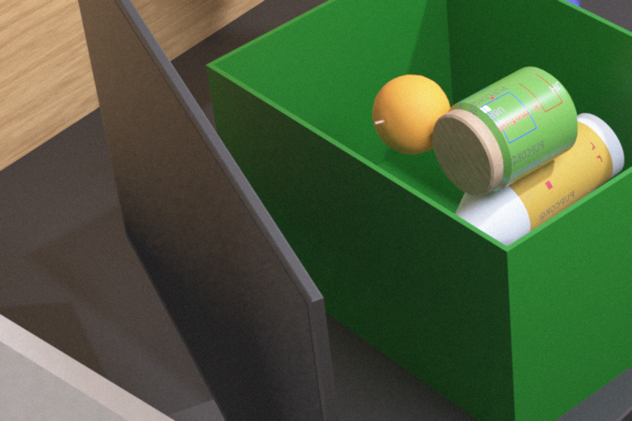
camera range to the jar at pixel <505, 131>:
1.67 m
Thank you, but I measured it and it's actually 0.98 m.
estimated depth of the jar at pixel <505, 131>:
0.98 m
